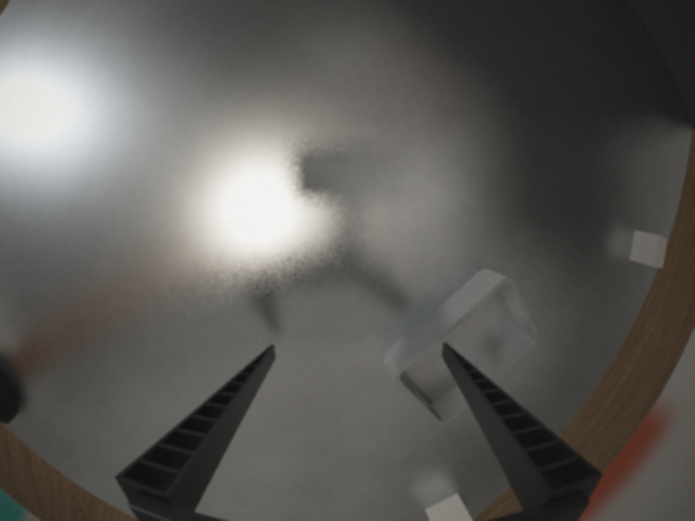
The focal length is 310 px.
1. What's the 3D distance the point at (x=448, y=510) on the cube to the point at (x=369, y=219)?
33.3 centimeters
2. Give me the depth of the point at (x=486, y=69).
17.4 centimeters
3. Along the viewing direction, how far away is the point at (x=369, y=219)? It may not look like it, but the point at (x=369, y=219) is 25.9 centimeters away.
25.9 centimeters
